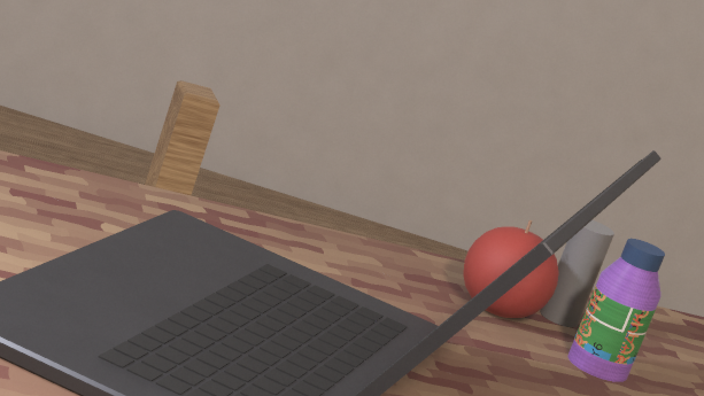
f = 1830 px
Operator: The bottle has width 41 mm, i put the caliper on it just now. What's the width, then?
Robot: 41 mm
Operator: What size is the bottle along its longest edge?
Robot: roughly 92 mm
